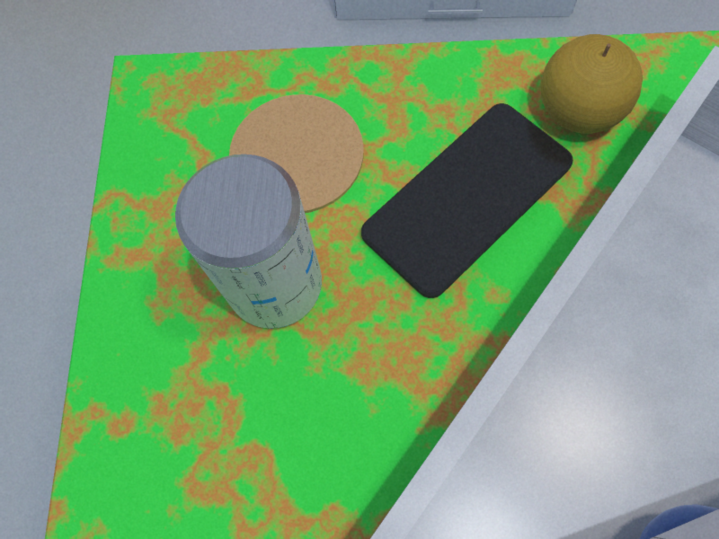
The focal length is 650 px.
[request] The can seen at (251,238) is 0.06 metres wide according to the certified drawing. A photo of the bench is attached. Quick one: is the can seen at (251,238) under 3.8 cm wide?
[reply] no
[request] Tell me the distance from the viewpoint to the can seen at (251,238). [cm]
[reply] approx. 30.6 cm
